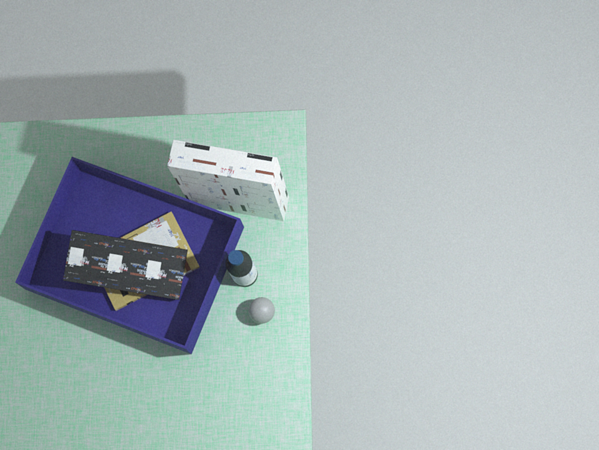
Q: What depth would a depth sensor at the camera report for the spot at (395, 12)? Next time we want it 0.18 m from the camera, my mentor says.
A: 3.56 m
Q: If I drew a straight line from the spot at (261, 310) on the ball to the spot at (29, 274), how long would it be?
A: 0.52 m
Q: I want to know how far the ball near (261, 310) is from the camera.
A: 2.64 m
